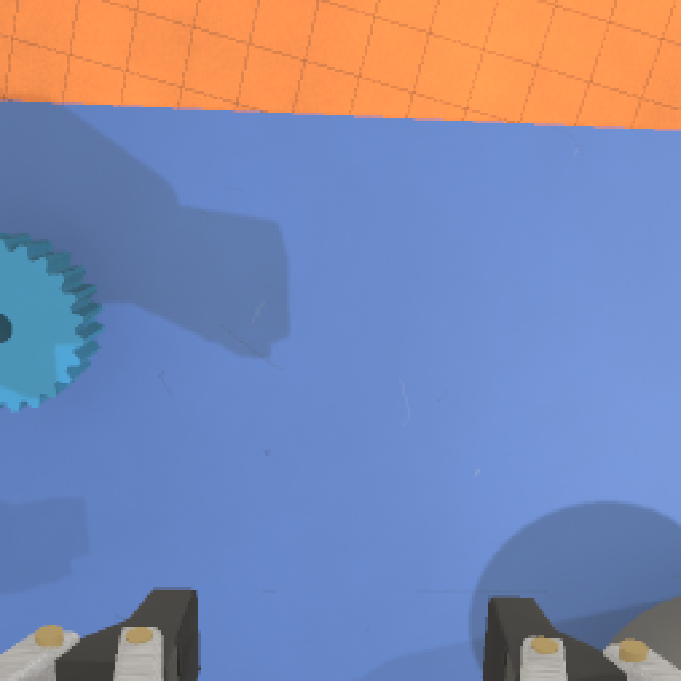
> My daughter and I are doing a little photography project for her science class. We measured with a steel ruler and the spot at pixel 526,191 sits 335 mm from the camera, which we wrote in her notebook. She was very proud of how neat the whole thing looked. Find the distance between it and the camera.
Using the given value, 335 mm.
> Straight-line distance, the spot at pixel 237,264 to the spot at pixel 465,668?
It comes to 203 mm.
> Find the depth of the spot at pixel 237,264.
It's 339 mm away.
